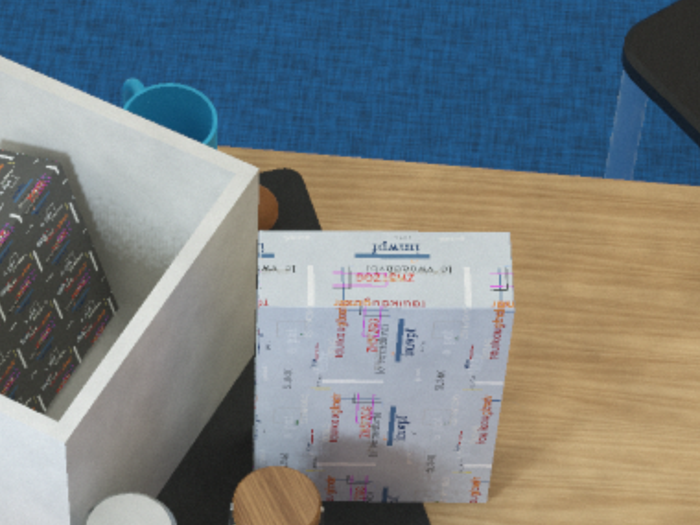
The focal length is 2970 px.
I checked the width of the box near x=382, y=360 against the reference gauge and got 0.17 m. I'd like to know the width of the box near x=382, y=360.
0.17 m
